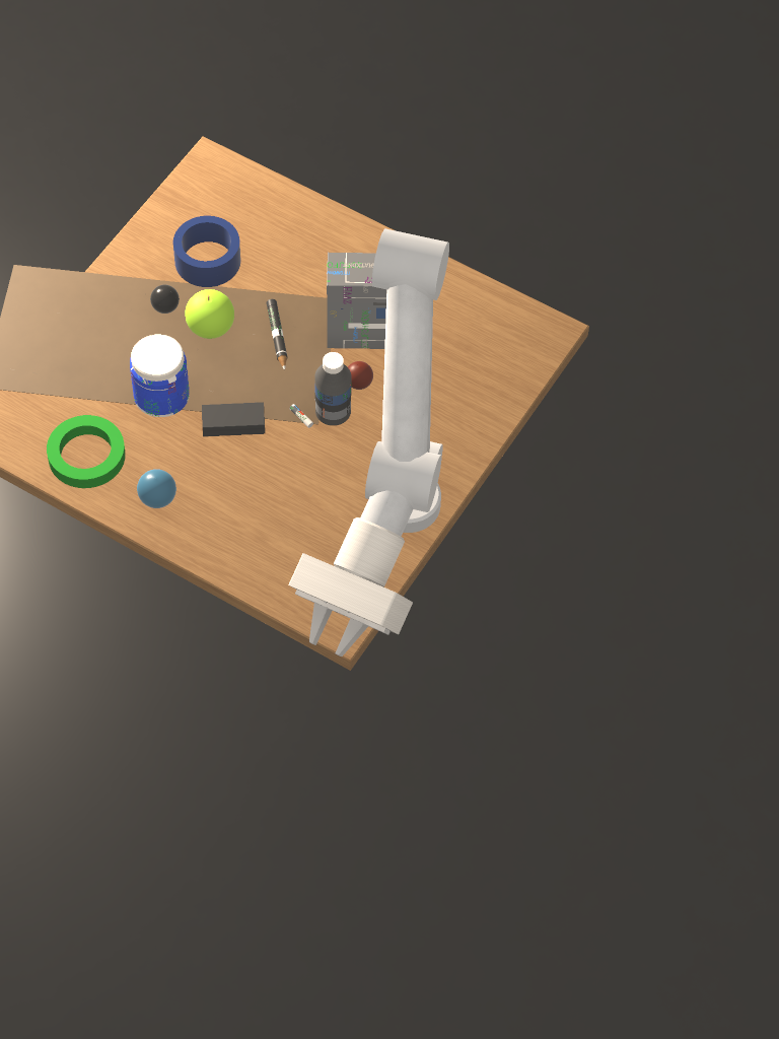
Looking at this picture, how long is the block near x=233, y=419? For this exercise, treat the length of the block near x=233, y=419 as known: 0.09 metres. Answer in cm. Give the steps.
Physical size = 9.0 cm (as stated)
No estimate is needed, so the answer is 9.0 cm.
